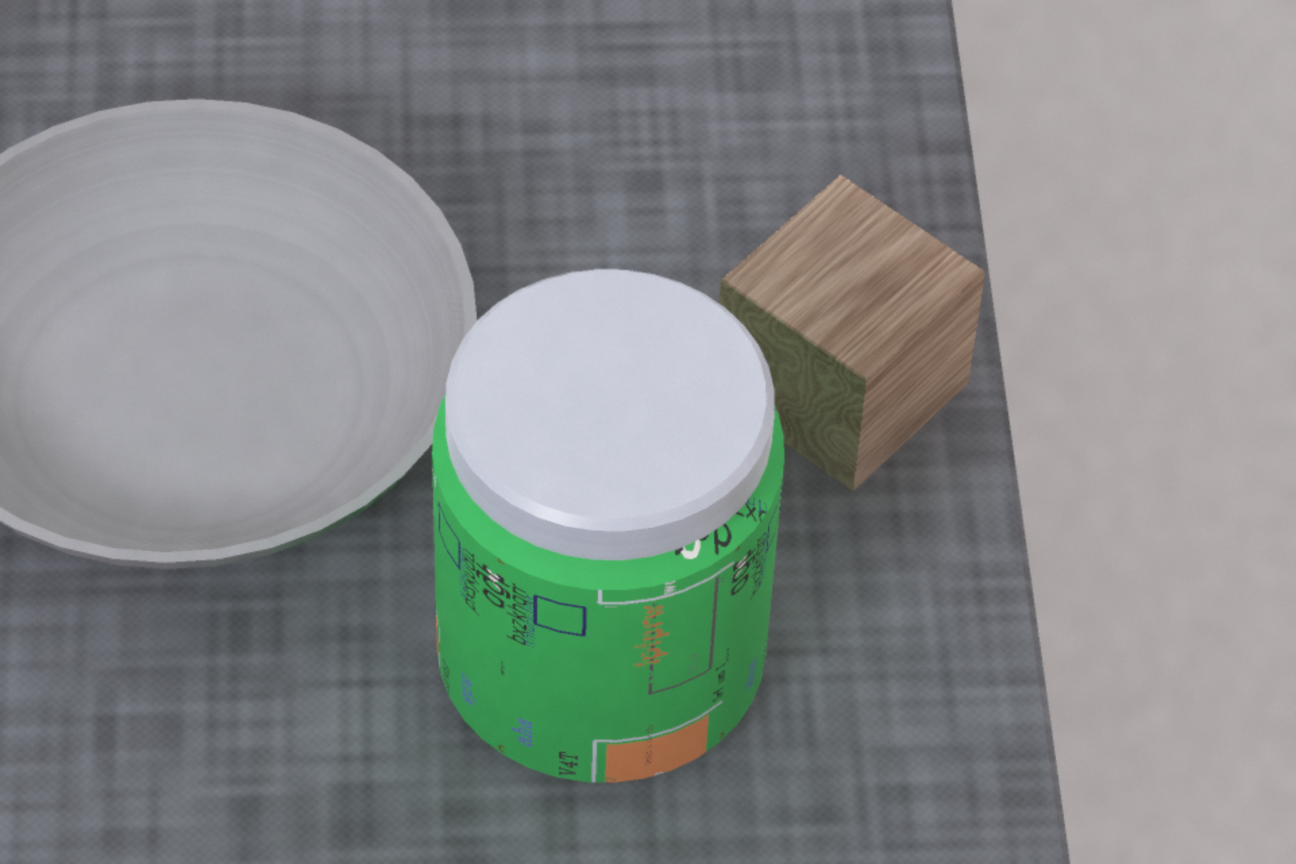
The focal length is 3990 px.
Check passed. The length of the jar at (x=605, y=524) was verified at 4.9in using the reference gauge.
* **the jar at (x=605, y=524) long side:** 4.9in
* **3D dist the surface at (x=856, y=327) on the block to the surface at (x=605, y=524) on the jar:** 5.3in
